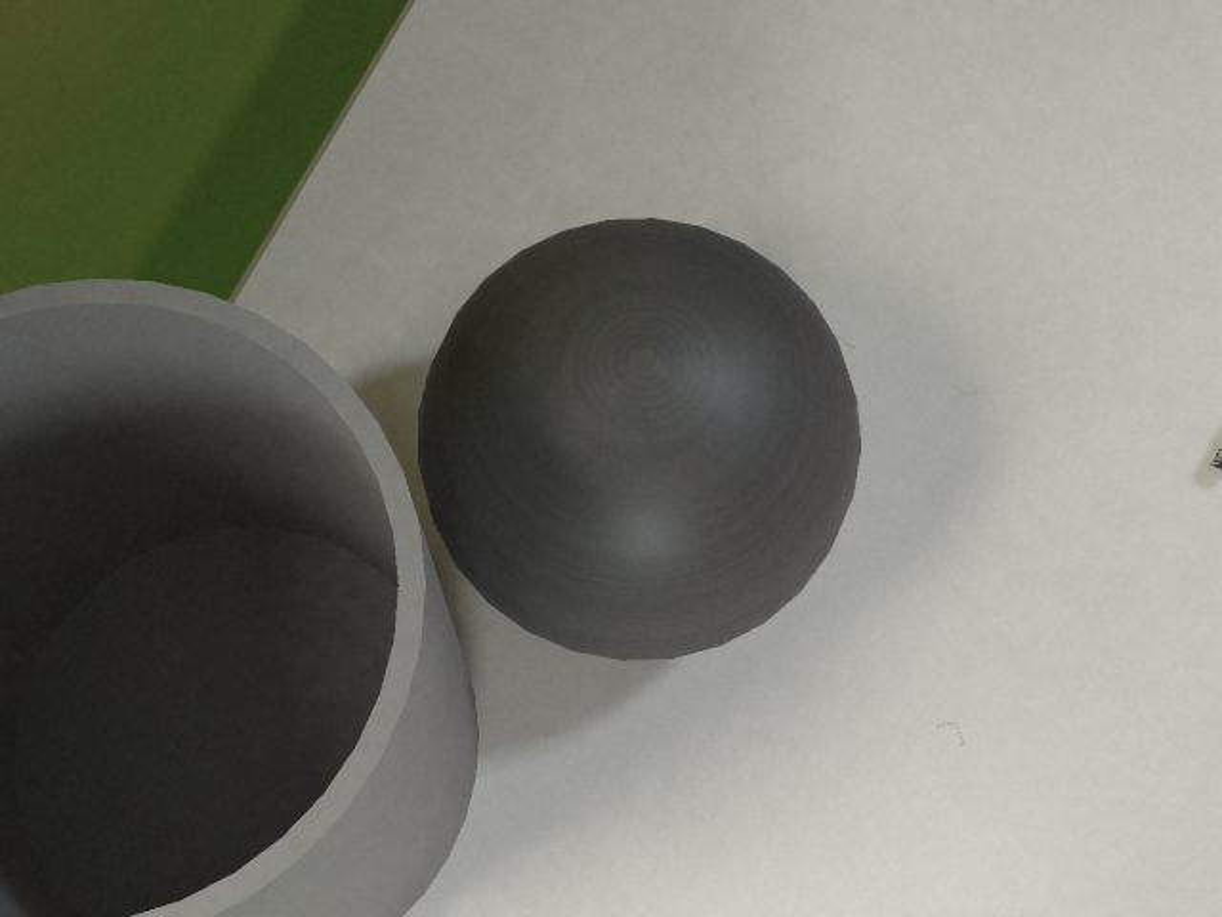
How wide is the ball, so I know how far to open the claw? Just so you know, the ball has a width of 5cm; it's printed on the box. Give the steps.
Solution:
Actual size ≈ 5.0 cm (given)
So the width is 5.0 cm.
